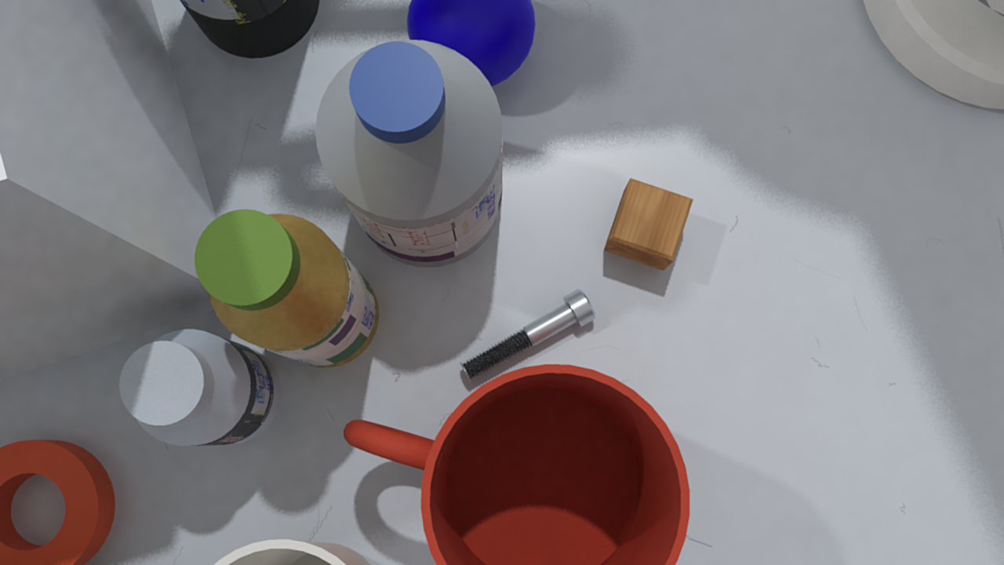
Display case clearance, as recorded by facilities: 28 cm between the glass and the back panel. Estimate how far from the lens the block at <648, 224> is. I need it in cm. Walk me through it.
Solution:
Actual size ≈ 3.0 cm
Edges: (615, 213), (681, 235)
Size in the image = √((681 - 615)² + (235 - 213)²) = 70 px
Focal length ≈ 1010 px
Distance from the camera = focal length · actual size / size in the image = 1010 · 3.0 / 70 = 43.3 cm
